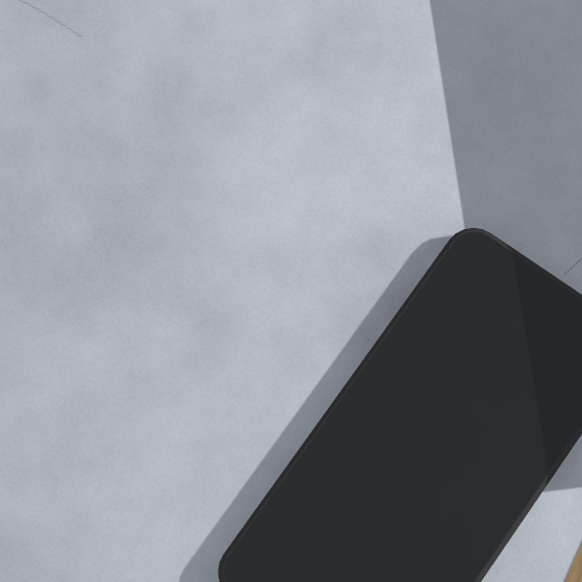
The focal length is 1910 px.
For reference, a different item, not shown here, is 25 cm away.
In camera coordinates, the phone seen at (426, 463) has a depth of 67 cm.
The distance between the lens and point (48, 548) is 67 cm.
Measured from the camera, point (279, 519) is 66 cm away.
